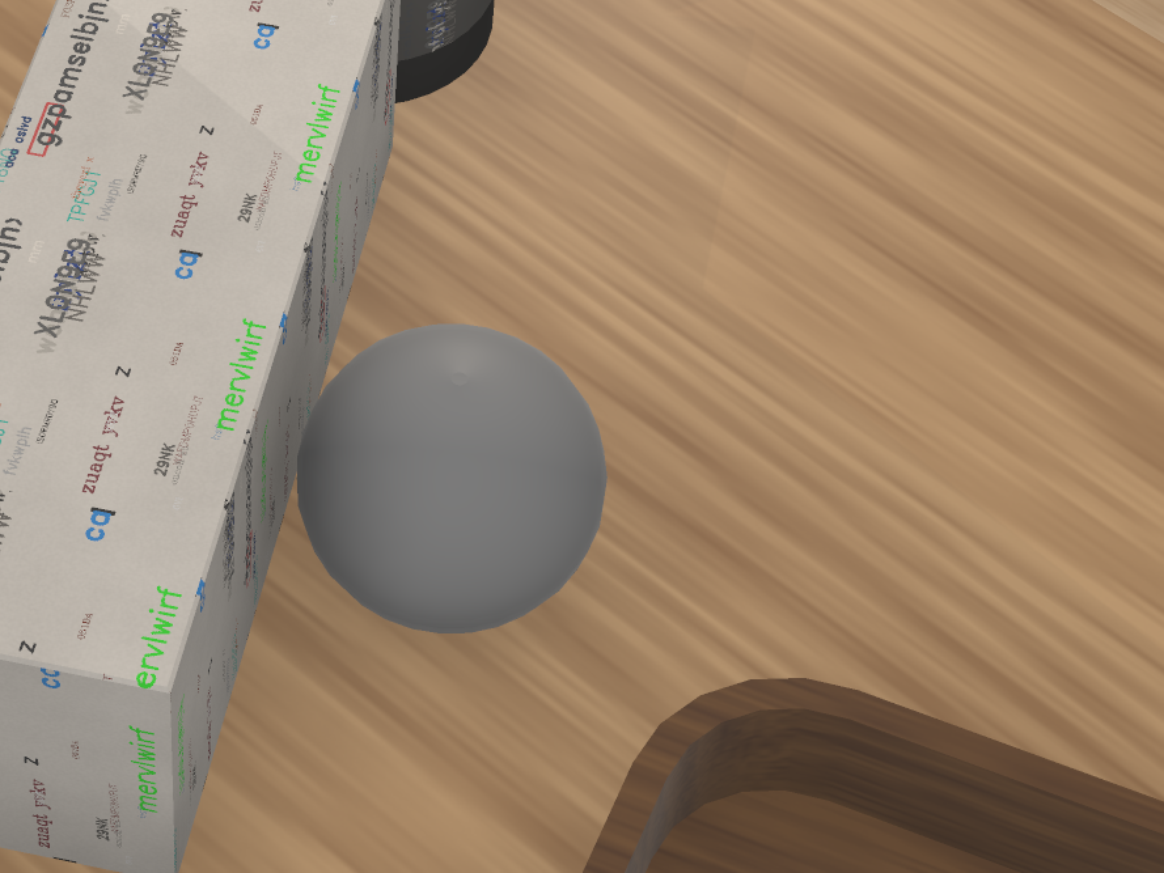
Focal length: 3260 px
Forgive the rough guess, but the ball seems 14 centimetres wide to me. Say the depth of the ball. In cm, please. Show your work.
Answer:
Actual size ≈ 6.5 cm
Edge pixels: (297, 478), (606, 478)
Size in pixels = 606 - 297 = 309 px
Depth = focal length * actual size / size in pixels = 3260 * 6.5 / 309 = 68.6 cm
